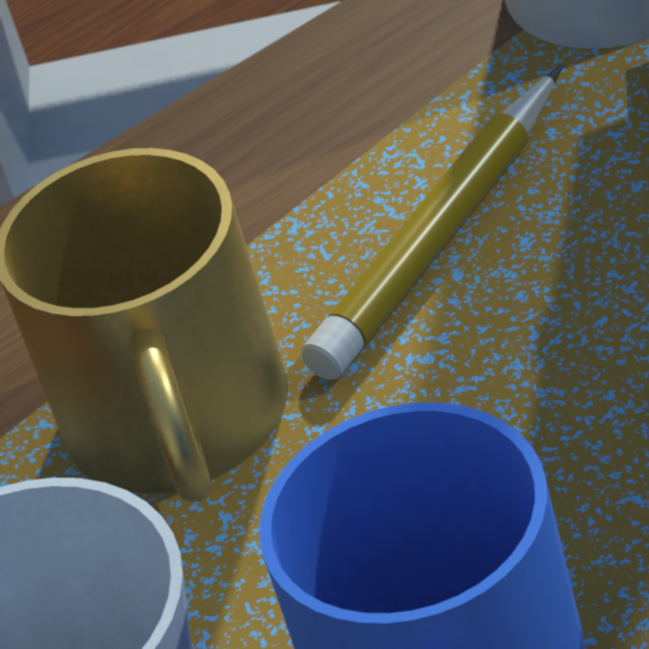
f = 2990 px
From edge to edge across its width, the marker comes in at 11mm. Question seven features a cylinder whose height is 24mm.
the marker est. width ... 11mm
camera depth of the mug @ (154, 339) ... 650mm
